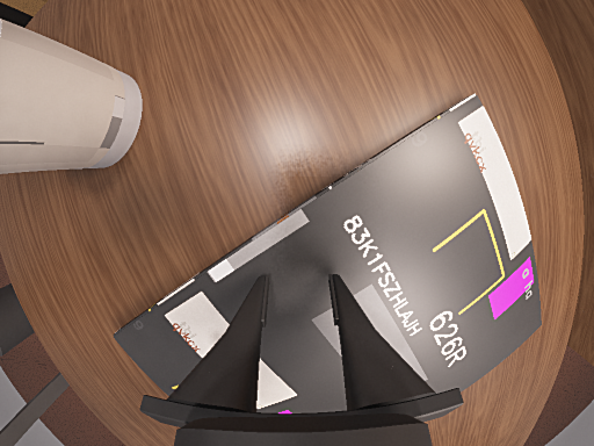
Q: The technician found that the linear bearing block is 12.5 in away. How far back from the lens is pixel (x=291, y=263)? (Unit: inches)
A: 4.2 in.
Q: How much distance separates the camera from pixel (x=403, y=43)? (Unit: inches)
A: 3.7 in.
